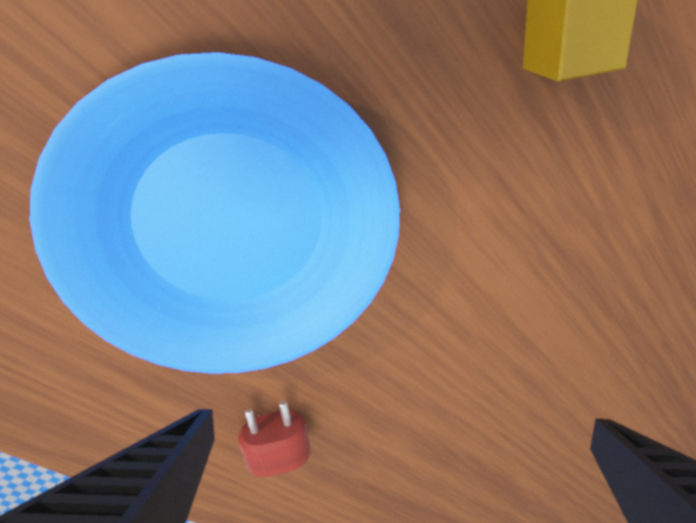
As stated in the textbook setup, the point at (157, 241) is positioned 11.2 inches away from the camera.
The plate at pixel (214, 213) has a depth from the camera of 11.1 inches.
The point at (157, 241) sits 11.2 inches from the camera.
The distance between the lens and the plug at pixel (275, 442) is 14 inches.
